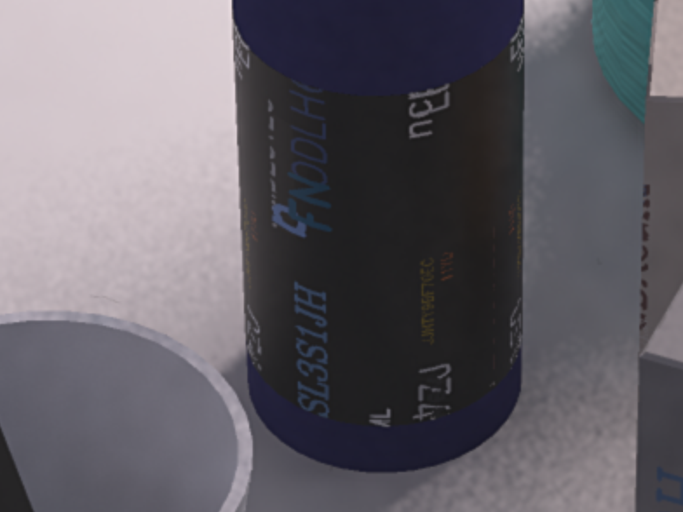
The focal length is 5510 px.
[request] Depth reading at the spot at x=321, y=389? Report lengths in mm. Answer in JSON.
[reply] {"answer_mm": 1252}
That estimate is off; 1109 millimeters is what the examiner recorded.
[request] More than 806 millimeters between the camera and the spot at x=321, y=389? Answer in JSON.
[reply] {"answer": true}
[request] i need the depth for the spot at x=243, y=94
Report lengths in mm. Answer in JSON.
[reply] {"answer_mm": 1077}
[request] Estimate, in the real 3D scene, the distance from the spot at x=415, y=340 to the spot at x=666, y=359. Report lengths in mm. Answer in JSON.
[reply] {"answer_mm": 330}
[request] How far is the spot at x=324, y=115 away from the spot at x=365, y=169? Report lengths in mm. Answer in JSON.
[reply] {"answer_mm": 15}
